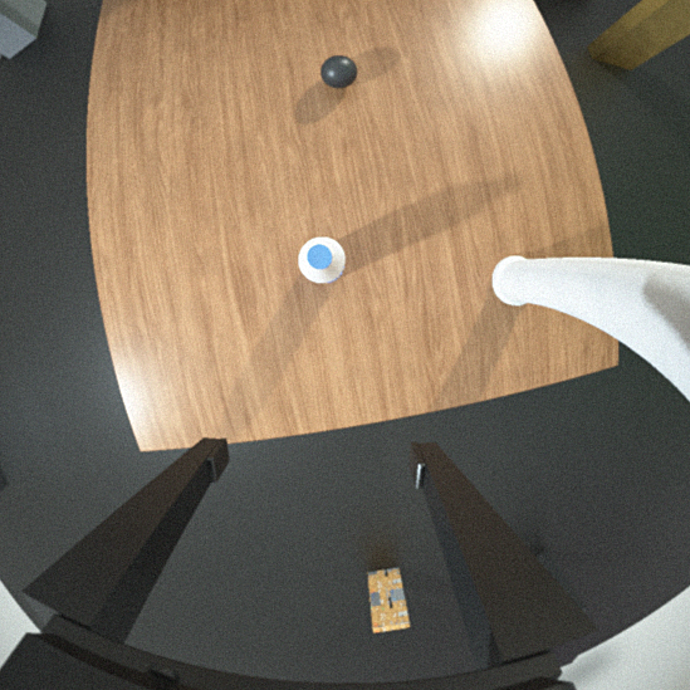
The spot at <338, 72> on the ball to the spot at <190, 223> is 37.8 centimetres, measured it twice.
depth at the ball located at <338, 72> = 47.3 centimetres
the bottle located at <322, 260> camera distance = 40 centimetres
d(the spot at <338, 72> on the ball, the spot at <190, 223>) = 37.8 centimetres
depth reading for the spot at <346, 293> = 60.2 centimetres
